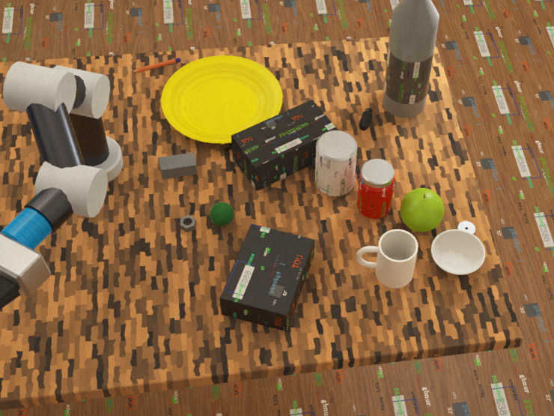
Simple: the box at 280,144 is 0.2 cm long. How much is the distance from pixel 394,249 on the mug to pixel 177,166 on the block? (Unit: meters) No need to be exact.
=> 0.4 metres.
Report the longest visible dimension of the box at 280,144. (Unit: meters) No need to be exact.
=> 0.2 cm can't be right. It looks like about 0.2 metres.
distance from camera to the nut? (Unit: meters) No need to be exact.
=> 1.7 metres.
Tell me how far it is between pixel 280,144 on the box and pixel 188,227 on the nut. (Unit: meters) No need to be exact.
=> 0.2 metres.
